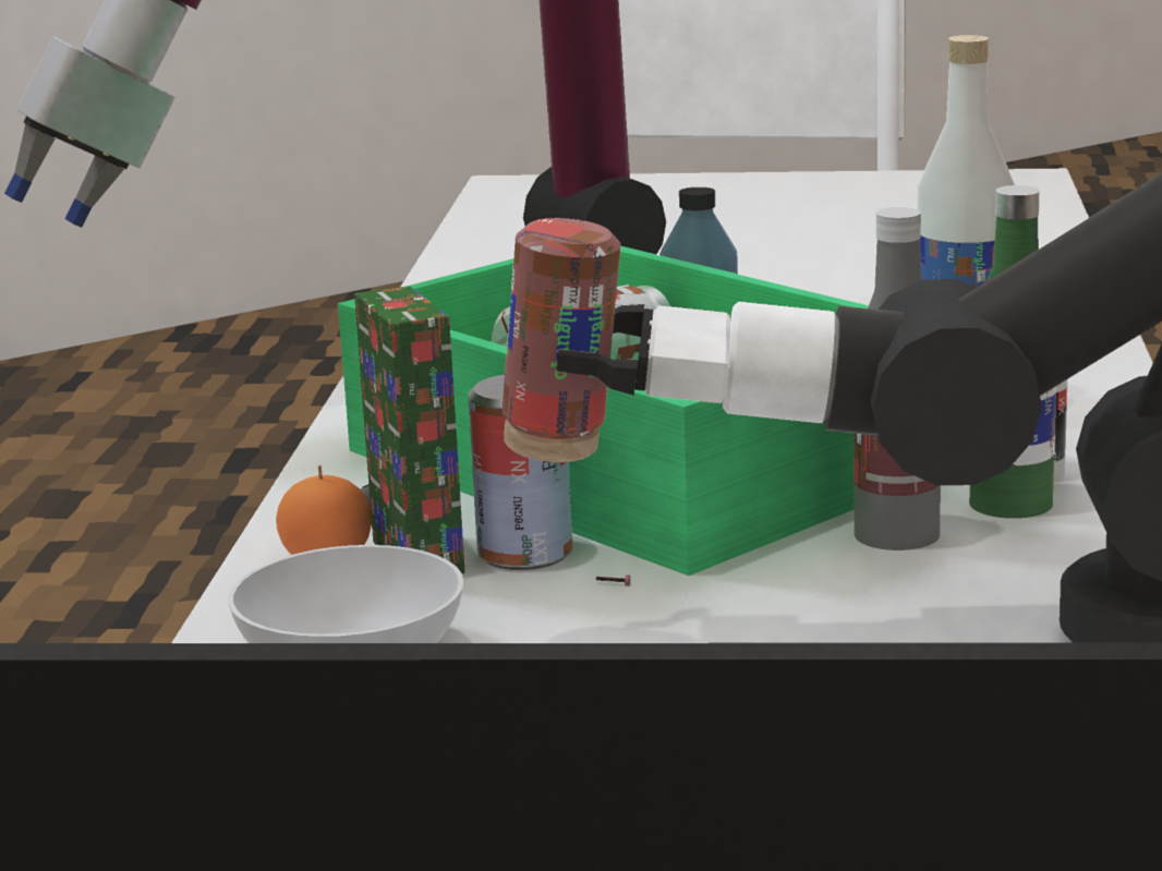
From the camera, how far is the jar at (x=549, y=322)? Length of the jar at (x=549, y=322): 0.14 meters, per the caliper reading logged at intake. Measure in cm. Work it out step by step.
Real span ≈ 14.0 cm (your figure)
Opposite edges: (547, 460), (570, 219)
Apparent span = √((570 - 547)² + (460 - 219)²) = 242 px
Focal length ≈ 2330 px
Depth = focal length · real span / apparent span = 2330 · 14.0 / 242 = 134.8 cm
